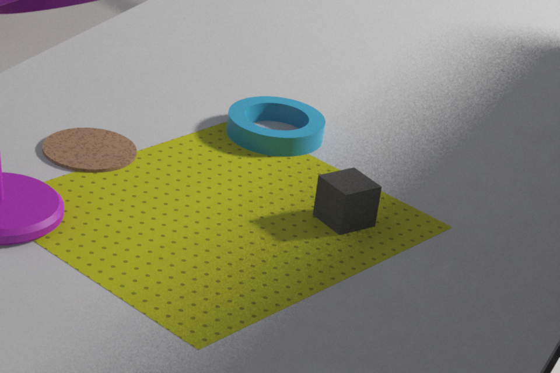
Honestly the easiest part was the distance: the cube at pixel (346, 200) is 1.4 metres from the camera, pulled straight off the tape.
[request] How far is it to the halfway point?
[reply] Going by the figure you gave, it's 0.7 metres.
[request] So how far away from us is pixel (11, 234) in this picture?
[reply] 1.315 metres from the camera.
